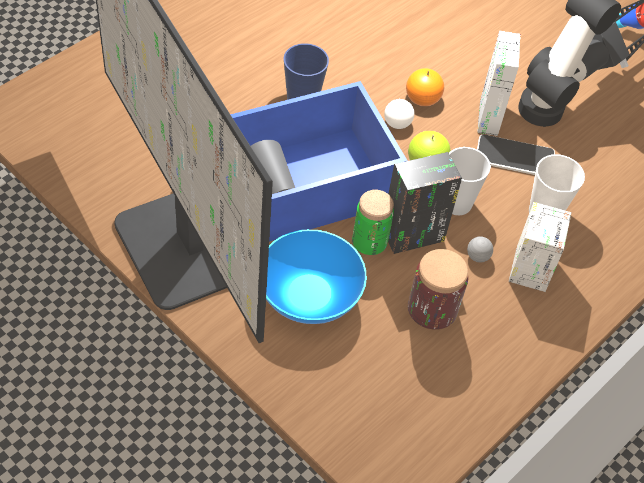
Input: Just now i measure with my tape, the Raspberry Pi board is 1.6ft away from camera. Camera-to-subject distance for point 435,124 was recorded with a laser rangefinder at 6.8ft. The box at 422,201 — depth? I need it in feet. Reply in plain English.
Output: Depth: 5.8ft.
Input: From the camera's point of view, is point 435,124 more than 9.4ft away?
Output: No
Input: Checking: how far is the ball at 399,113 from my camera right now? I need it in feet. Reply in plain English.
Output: 6.6ft from the camera.
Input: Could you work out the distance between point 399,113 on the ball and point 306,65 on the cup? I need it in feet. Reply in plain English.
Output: 0.7ft
